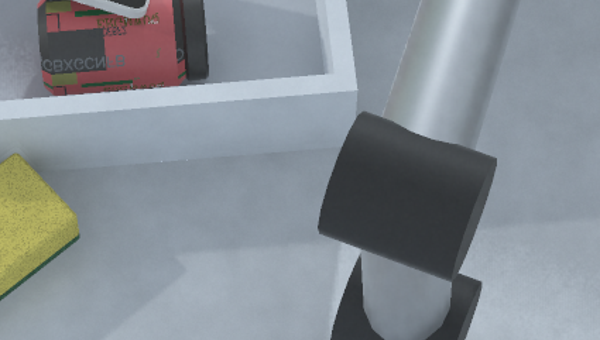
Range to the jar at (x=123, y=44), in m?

About 1.49m.

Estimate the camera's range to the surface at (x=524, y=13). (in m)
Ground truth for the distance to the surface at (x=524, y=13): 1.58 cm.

I think there's been a mix-up: it looks like 1.58m, not 1.58 cm.

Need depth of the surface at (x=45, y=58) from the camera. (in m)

About 1.49m.

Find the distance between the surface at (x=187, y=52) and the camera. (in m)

About 1.5m.

